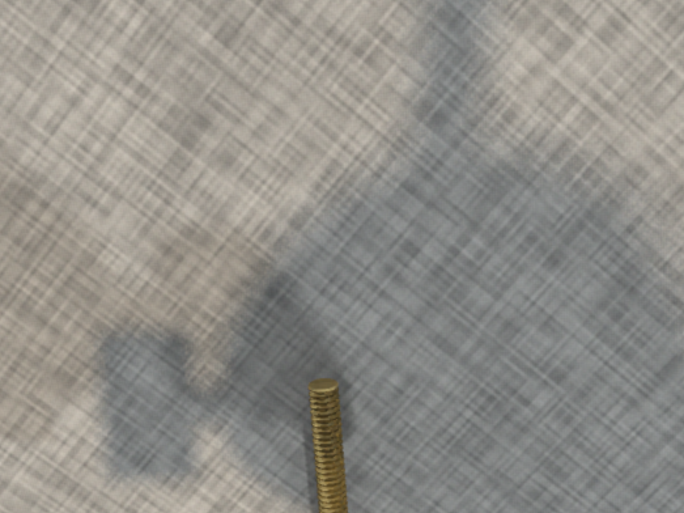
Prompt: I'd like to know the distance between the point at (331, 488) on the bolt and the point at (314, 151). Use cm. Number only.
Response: 8.6

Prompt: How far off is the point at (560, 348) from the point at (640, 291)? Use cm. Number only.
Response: 2.5

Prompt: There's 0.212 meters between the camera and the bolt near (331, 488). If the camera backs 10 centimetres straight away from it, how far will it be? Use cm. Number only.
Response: 31.2

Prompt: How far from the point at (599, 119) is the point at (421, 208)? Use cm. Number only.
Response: 4.7

